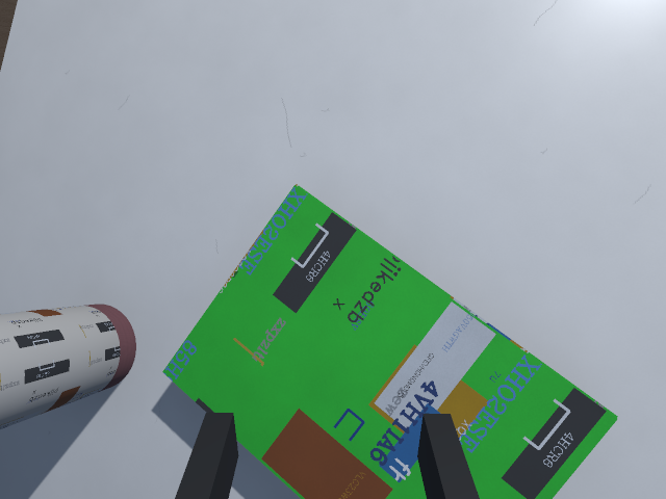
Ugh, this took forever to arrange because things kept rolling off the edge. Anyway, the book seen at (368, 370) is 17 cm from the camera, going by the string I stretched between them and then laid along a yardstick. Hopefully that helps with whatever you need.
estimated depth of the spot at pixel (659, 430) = 16.8 cm
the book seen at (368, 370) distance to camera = 17 cm
